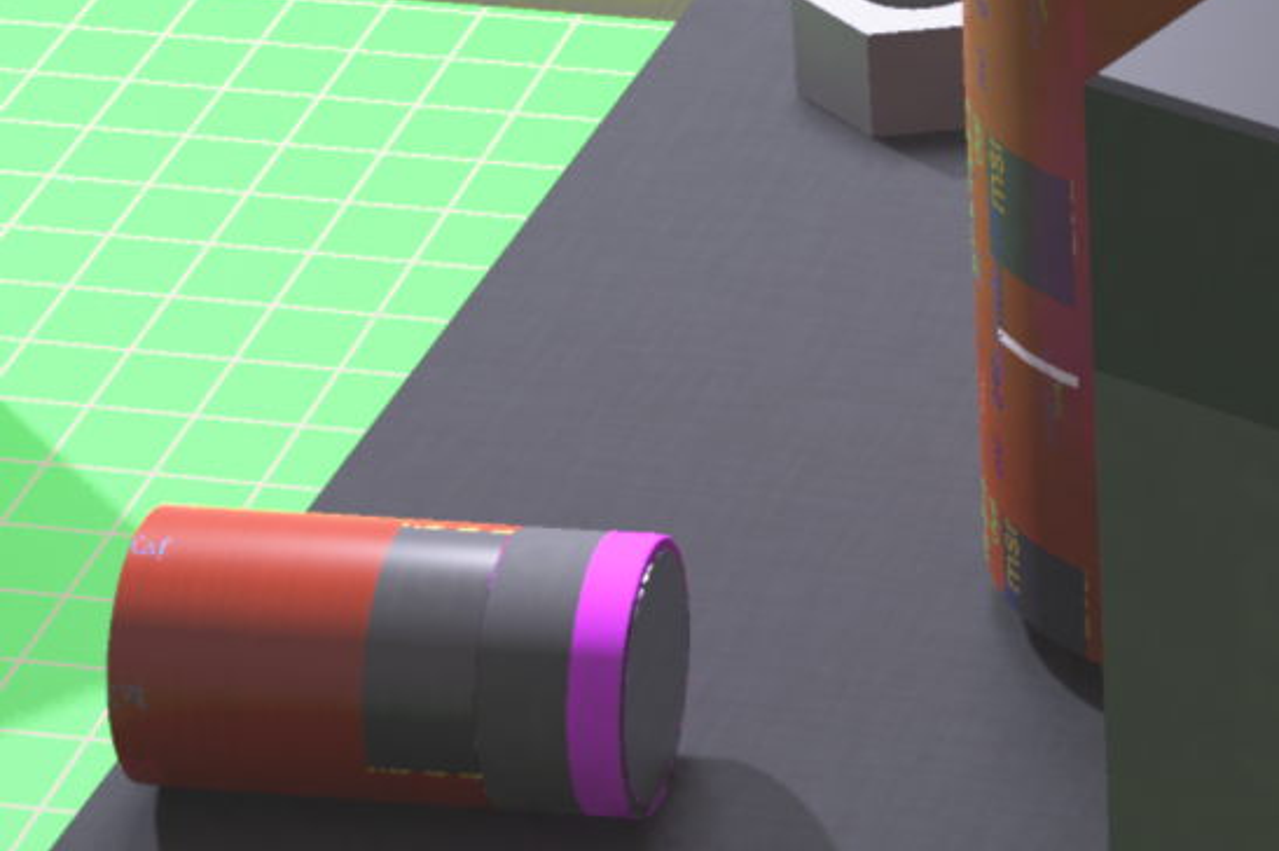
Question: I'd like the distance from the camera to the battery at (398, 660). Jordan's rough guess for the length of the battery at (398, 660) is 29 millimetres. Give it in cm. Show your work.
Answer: Real size: about 6.7 cm
Edge pixels: (108, 640), (686, 679)
Size in pixels = sqrt((686 - 108)^2 + (679 - 640)^2) = 579 px
Focal length: about 5840 px
Distance = focal length * real size / size in pixels = 5840 * 6.7 / 579 = 67.6 cm
